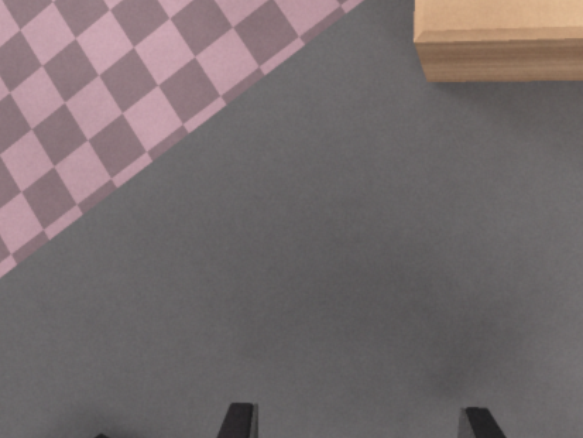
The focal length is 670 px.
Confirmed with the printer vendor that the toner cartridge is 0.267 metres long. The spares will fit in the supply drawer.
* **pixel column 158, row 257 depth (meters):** 0.159
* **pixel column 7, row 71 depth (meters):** 0.168
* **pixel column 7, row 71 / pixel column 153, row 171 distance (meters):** 0.049
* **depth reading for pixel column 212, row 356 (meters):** 0.157
